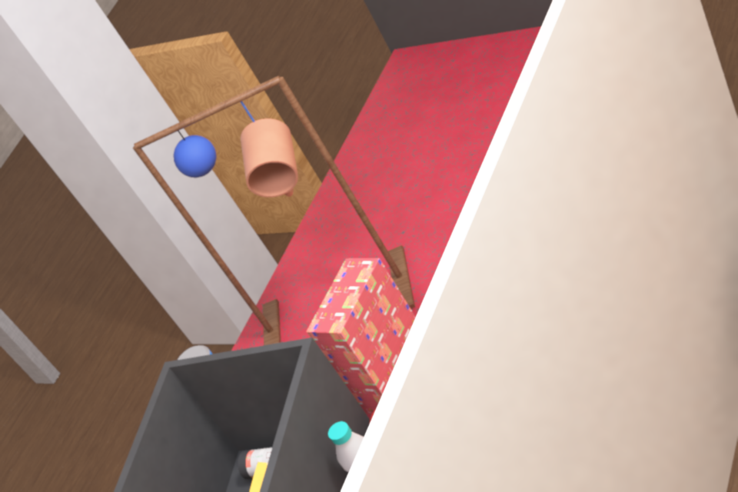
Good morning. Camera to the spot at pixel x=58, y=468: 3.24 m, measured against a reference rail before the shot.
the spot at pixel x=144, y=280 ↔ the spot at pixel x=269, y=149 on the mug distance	1.51 m
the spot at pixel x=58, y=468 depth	3.24 m
